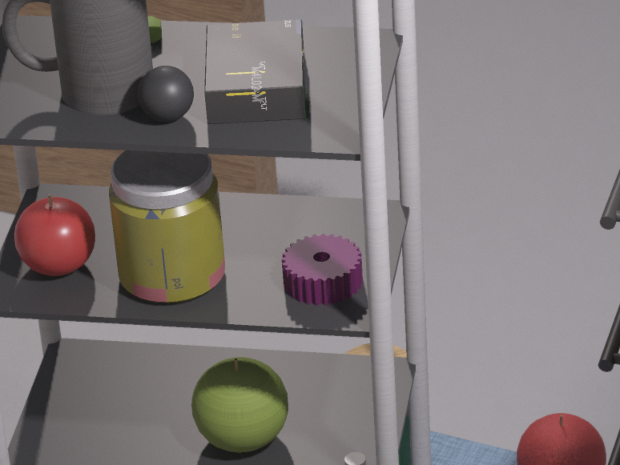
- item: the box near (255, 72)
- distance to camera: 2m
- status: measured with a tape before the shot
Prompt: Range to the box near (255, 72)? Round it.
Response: 2m.

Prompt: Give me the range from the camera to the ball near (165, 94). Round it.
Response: 2m.

